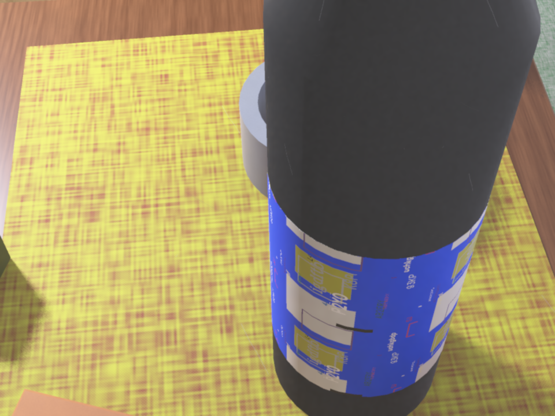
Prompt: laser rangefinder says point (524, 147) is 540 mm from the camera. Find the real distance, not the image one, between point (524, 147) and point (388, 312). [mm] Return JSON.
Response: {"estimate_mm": 257}

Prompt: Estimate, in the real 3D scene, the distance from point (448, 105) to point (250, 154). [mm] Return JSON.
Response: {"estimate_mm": 272}

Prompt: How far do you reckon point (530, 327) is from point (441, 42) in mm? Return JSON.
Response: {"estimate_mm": 271}

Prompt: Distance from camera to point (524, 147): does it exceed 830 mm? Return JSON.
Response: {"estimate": false}

